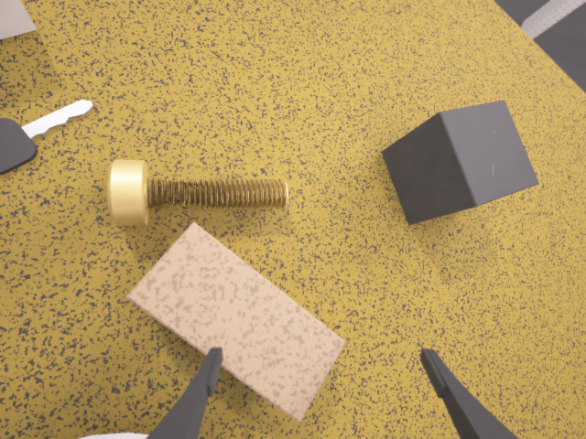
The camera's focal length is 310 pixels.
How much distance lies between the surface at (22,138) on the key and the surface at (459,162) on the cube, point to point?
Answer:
216mm
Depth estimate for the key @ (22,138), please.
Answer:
147mm
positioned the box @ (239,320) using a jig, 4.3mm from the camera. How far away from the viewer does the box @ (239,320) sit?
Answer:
Roughly 120mm. The 4.3mm figure must have the wrong number or unit.
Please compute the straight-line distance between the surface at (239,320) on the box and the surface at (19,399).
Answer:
101mm
